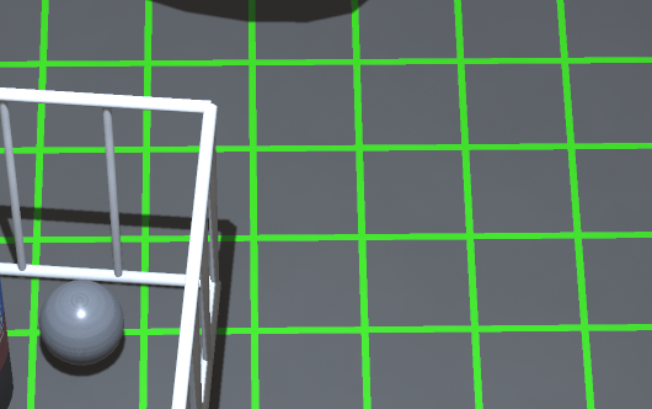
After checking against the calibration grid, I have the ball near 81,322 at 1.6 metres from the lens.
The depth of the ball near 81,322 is 1.6 metres.
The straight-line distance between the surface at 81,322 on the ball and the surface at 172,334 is 0.06 metres.
